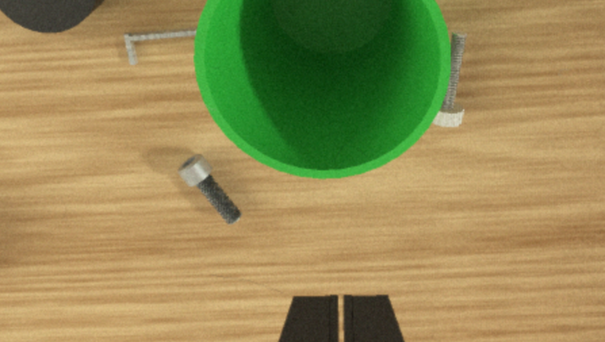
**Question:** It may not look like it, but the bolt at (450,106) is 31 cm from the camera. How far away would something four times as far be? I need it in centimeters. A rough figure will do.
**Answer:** It works out to 124 cm.

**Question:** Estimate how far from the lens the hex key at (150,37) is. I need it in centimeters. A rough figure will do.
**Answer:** It's 31 cm away.

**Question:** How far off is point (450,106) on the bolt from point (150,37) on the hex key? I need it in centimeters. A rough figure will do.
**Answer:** 12 cm

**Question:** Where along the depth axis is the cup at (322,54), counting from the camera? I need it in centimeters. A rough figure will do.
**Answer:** It's 31 cm away.

